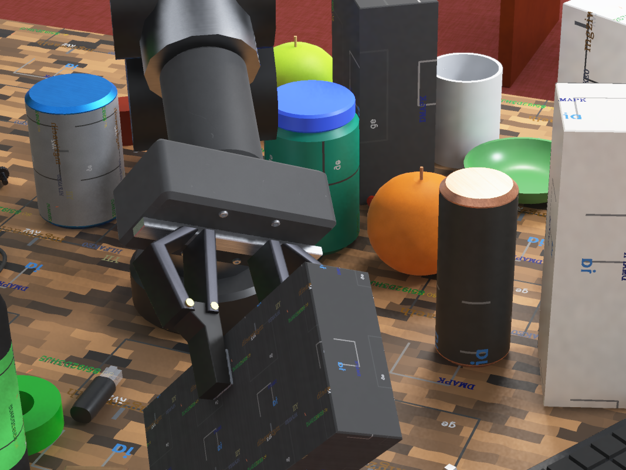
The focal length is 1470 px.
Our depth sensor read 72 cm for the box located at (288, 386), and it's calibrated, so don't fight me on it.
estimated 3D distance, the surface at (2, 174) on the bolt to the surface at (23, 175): 2 cm
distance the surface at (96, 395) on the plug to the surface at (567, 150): 35 cm
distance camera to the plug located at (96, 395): 98 cm
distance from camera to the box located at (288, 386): 72 cm
